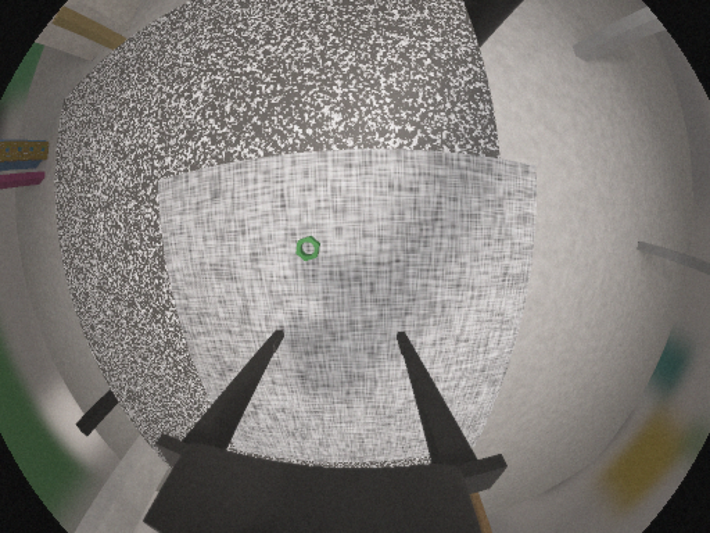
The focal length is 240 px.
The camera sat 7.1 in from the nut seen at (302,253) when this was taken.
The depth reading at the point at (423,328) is 8 in.
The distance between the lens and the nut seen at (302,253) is 7.1 in.
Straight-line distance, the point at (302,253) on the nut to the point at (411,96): 5.9 in.
